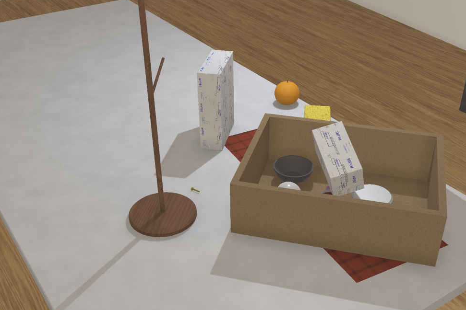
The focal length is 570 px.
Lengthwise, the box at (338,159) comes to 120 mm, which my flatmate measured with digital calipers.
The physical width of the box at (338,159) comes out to 60 mm.
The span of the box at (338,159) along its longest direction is 120 mm.
